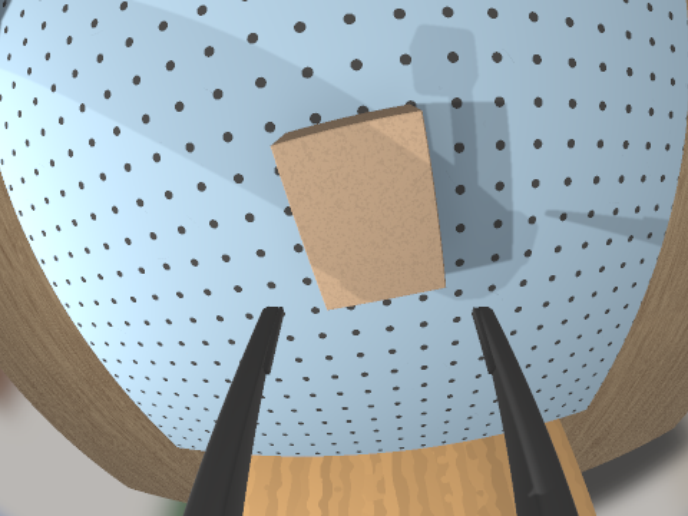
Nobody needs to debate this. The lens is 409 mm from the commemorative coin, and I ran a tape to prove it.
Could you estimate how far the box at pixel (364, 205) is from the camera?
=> 185 mm.
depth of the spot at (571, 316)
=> 285 mm.
